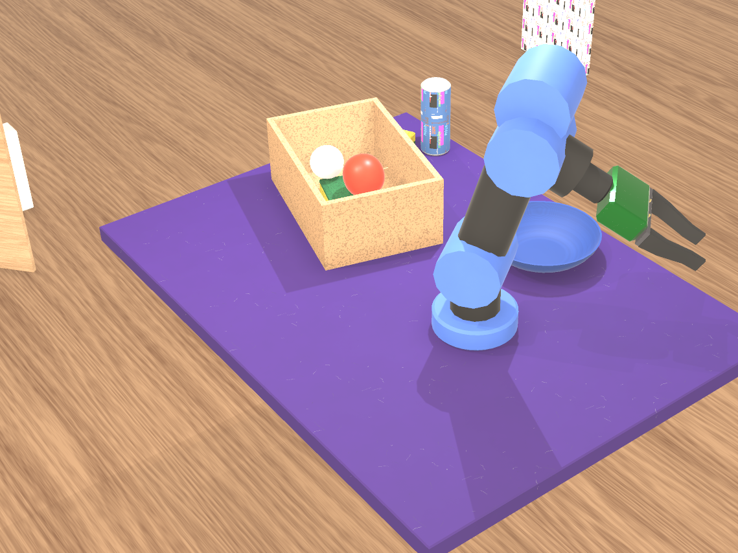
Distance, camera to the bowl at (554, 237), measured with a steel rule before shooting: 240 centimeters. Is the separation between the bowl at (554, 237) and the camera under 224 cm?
No.

